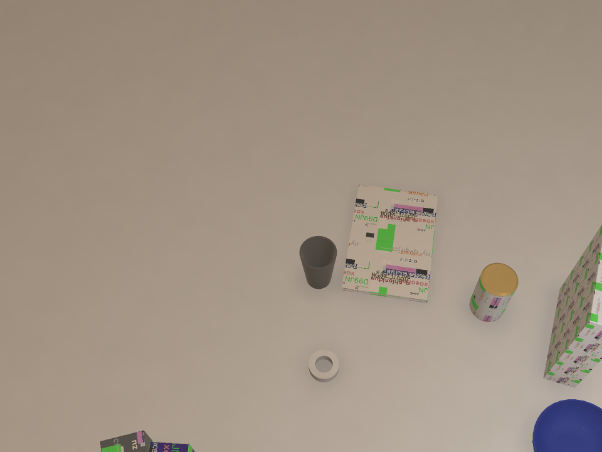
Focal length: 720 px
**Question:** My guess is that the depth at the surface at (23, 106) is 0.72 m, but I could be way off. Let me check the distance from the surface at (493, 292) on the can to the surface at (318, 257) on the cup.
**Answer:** 0.34 m or so.

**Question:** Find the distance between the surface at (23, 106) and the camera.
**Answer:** Around 1.65 m.

